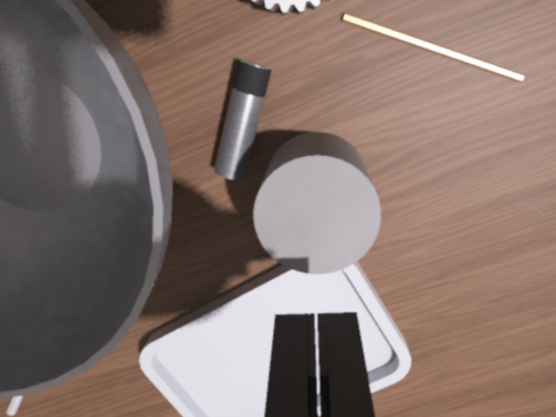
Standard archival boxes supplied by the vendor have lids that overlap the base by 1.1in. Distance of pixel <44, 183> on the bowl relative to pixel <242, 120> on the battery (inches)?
4.1in
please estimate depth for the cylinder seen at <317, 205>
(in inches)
6.6in
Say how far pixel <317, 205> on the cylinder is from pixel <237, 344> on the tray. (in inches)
4.6in
